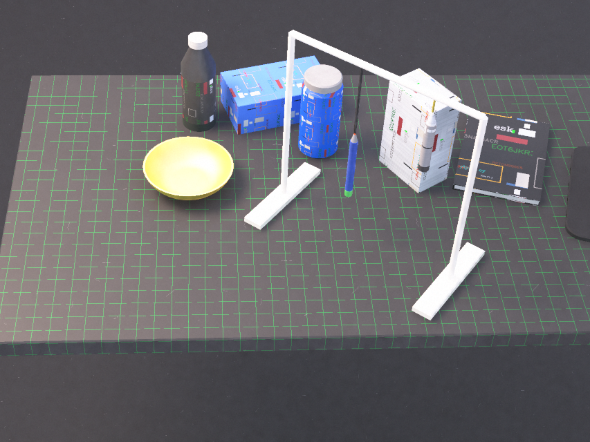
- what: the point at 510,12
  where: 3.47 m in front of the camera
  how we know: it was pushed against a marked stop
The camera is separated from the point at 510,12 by 3.47 m.
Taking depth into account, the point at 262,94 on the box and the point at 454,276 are 0.46 m apart.
